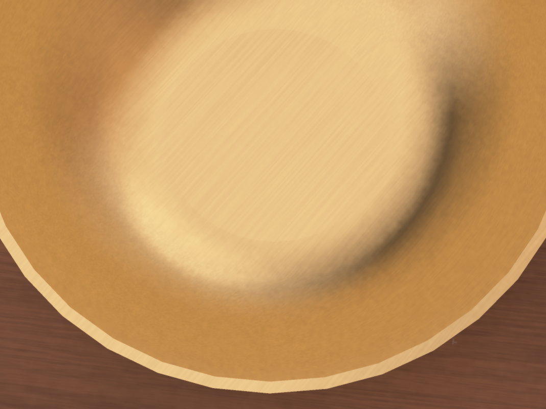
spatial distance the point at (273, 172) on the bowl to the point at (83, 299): 7.6 cm
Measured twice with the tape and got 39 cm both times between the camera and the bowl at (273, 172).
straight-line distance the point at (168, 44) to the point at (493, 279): 13 cm
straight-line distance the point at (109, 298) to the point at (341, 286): 6.9 cm
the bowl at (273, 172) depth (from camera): 39 cm
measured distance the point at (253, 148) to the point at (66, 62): 6.2 cm
